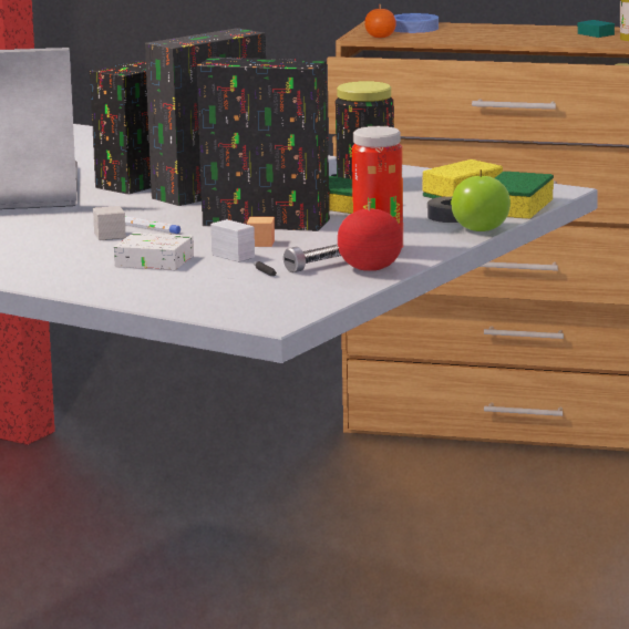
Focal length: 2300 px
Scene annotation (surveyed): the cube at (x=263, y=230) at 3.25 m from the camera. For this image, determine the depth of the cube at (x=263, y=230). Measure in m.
3.25 m
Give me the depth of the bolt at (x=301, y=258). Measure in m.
3.11 m
